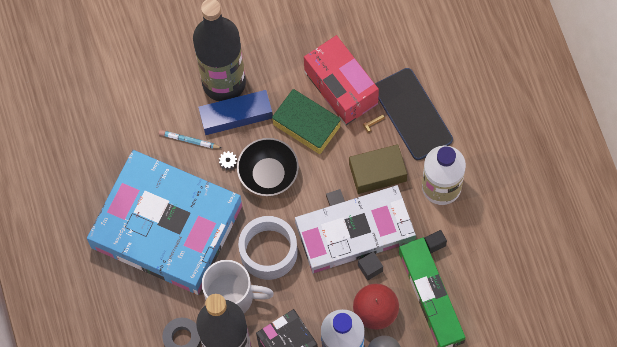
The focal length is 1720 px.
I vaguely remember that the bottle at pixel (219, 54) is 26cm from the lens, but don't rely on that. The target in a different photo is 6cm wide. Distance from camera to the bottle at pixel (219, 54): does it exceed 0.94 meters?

yes

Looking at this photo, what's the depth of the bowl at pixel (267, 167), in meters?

2.92 meters, roughly.

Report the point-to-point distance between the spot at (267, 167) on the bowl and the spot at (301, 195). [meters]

Just about 0.08 meters.

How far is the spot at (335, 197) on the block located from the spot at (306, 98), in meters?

Around 0.18 meters, point to point.

